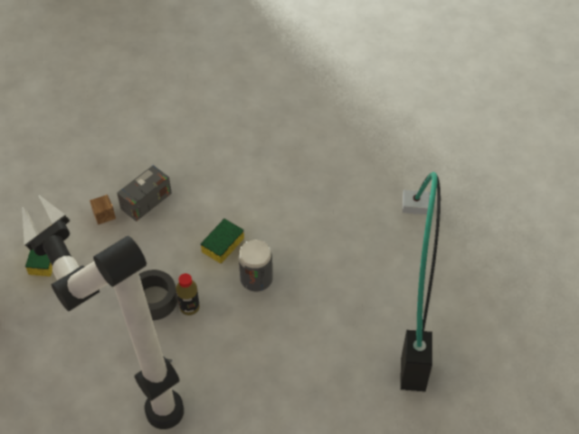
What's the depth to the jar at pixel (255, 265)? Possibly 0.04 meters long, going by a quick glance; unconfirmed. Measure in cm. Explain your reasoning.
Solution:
True size ≈ 12.3 cm
Edges: (254, 239), (257, 290)
Apparent size = √((257 - 254)² + (290 - 239)²) = 51 px
Focal length ≈ 950 px
Depth = focal length × true size / apparent size = 950 × 12.3 / 51 = 229.1 cm
